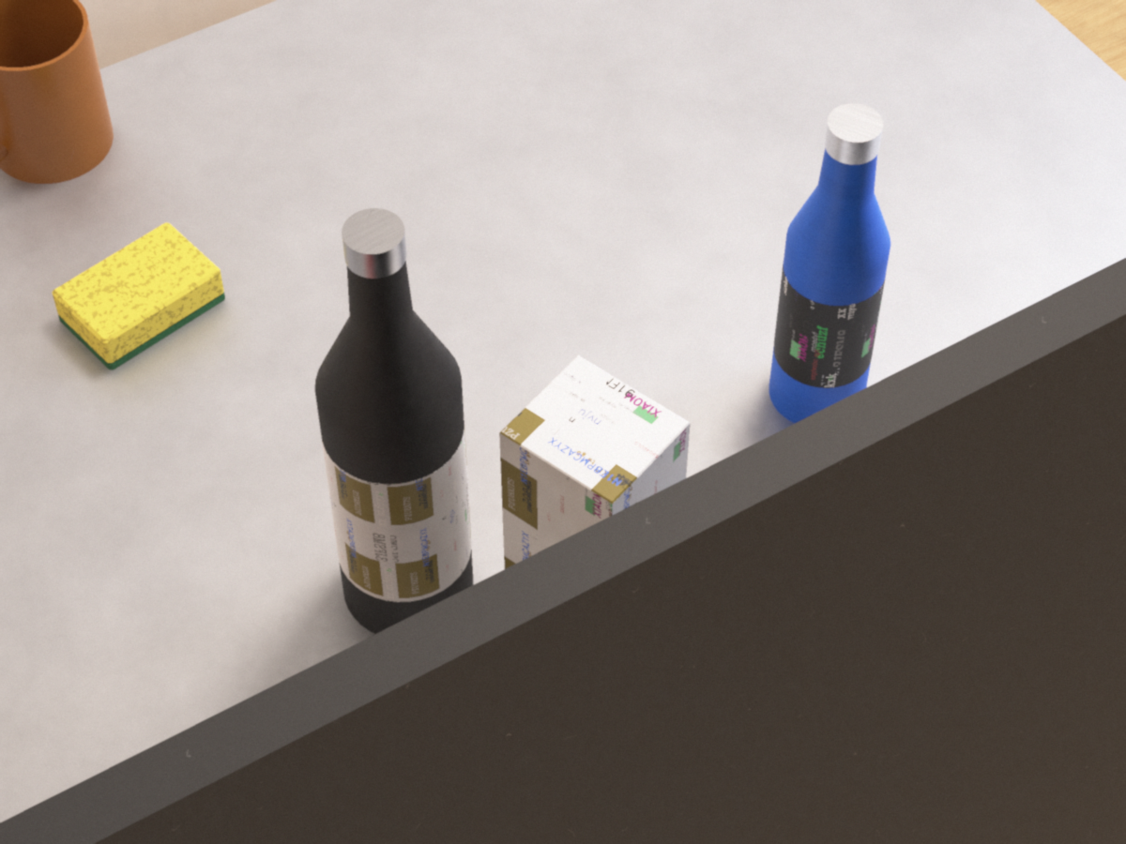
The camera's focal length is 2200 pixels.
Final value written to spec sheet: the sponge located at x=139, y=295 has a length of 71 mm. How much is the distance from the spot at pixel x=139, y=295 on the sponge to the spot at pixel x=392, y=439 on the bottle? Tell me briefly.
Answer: It comes to 250 mm.
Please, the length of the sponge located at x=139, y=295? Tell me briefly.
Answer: From what you told me, 71 mm.
